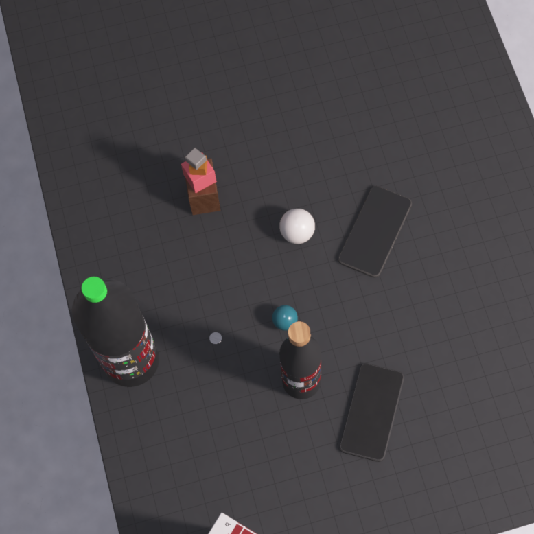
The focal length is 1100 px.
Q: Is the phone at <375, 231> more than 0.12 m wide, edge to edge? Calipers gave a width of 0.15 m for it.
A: Yes.
